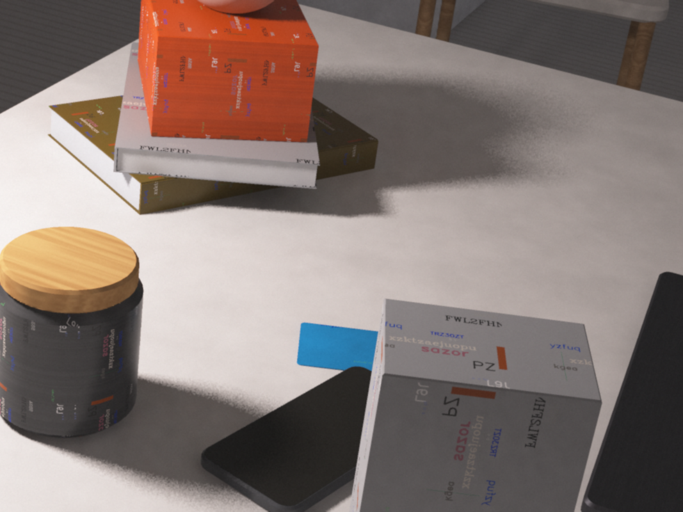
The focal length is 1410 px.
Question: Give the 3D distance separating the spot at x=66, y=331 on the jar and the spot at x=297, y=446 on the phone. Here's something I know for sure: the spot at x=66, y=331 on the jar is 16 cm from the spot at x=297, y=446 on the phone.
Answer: 16 cm.

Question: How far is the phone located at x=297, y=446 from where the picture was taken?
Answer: 87.1 cm.

